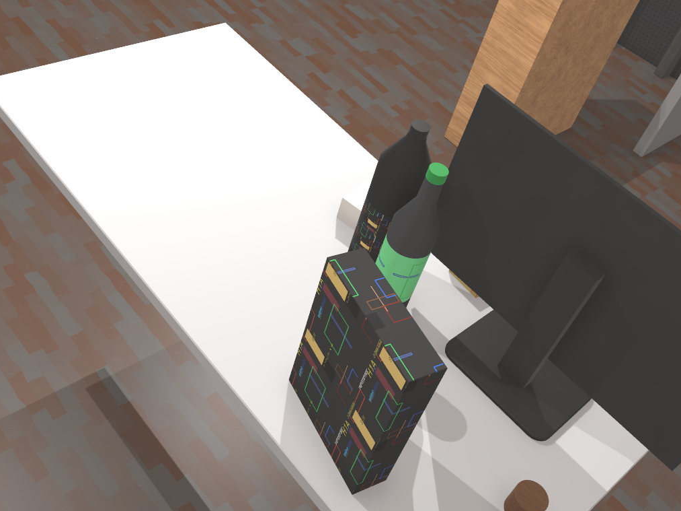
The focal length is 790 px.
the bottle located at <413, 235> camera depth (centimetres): 119.6
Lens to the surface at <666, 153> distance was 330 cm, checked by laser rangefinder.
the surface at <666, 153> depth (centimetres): 330
